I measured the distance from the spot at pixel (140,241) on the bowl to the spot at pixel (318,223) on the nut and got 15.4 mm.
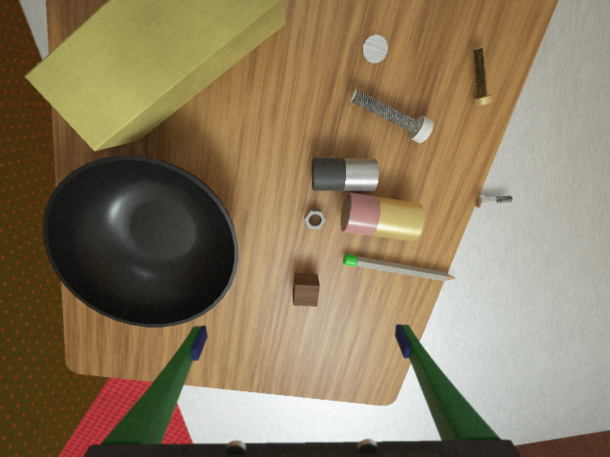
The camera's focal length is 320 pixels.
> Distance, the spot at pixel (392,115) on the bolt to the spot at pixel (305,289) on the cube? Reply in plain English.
Approximately 16 centimetres.
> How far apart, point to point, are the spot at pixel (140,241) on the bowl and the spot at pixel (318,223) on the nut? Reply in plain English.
It looks closer to 15.4 centimetres, so I'd double-check that 15.4 mm.
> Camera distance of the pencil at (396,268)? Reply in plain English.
About 29.8 centimetres from the camera.
